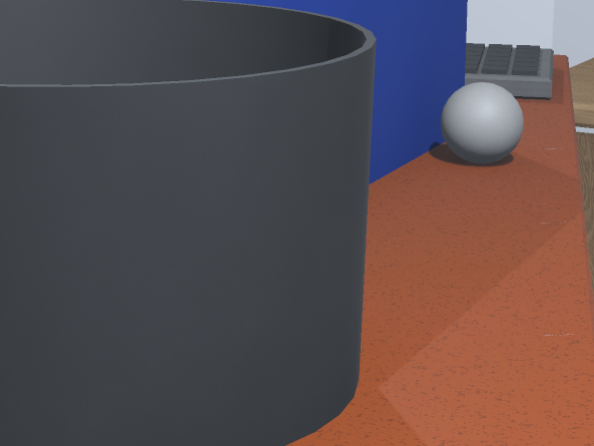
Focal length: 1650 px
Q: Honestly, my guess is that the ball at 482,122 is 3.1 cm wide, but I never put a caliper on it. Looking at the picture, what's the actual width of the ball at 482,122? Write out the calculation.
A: Distance from the camera ≈ 85.6 cm
Endpoints: (441, 122), (523, 122)
Apparent size = 523 - 441 = 82 px
Real size = distance from the camera · apparent size / focal length = 85.6 · 82 / 1650 = 4.3 cm
